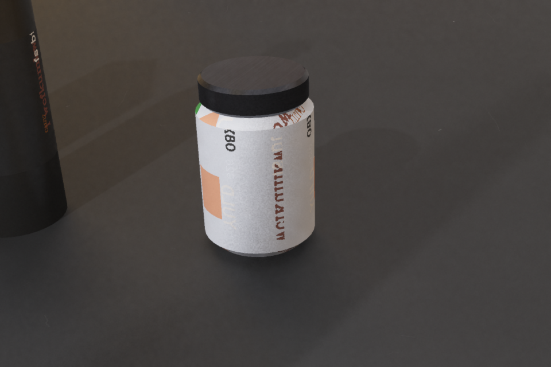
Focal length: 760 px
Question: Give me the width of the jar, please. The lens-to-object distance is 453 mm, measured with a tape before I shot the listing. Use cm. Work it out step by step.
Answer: Depth ≈ 45.3 cm (your figure)
Opposite edges: (199, 157), (314, 155)
Size in the image = √((314 - 199)² + (157 - 155)²) = 115 px
True size = depth · size in the image / focal length = 45.3 · 115 / 760 = 6.9 cm
